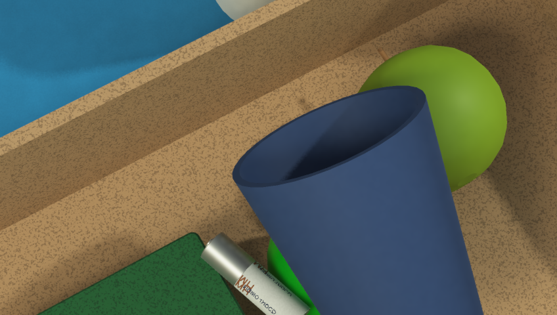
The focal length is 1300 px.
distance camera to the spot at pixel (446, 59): 56.3 centimeters.
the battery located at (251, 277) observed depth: 54.2 centimeters.
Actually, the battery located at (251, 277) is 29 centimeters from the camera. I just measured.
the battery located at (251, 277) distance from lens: 29 centimeters.
